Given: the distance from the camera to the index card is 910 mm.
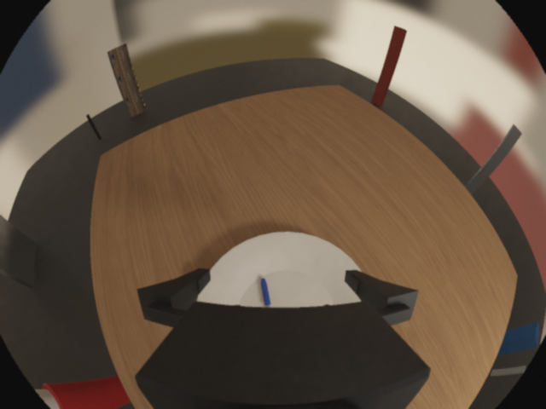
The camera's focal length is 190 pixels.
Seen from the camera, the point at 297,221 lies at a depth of 268 mm.
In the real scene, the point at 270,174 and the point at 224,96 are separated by 2585 mm, point to point.
